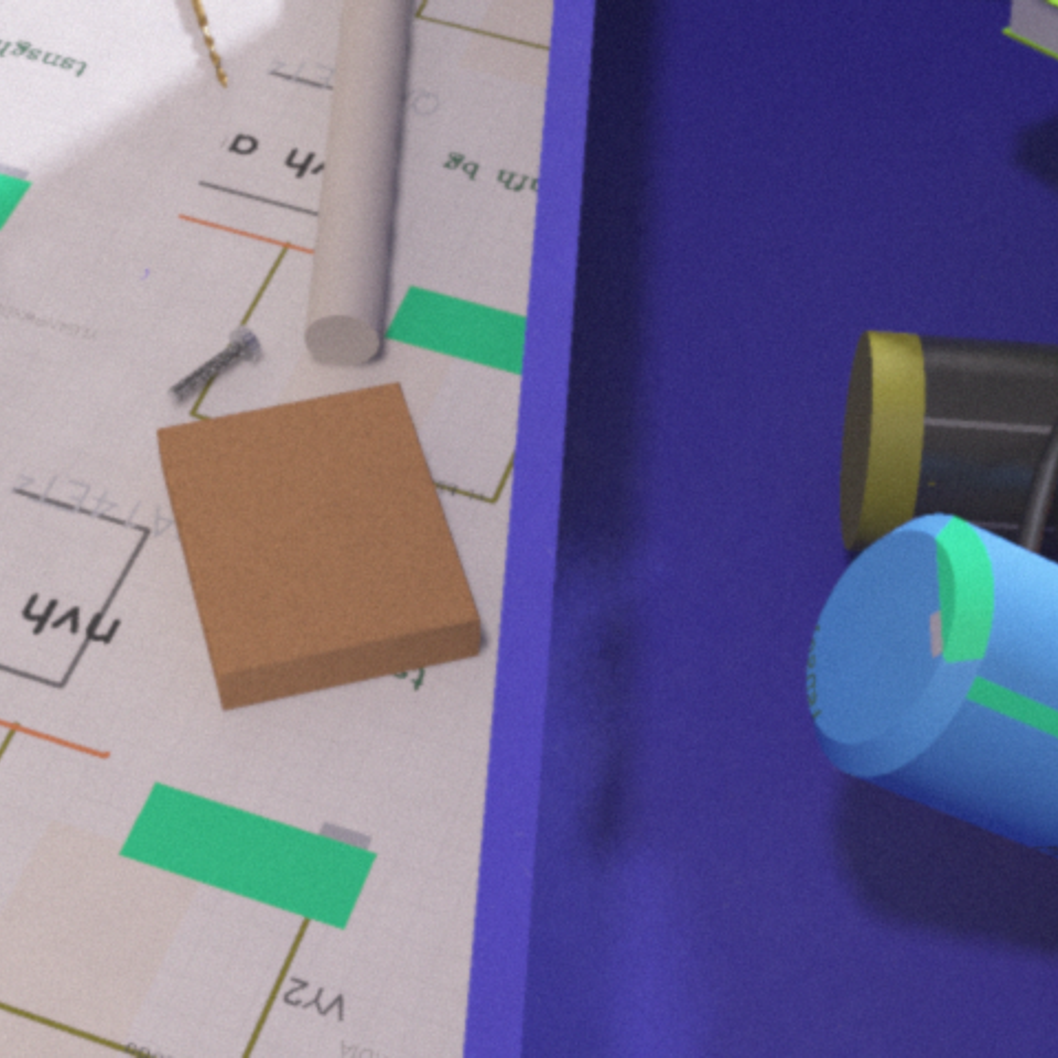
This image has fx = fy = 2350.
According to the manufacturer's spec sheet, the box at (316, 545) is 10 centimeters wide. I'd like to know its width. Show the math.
Physical span ≈ 10.0 cm (your figure)
So the width is 10.0 cm.
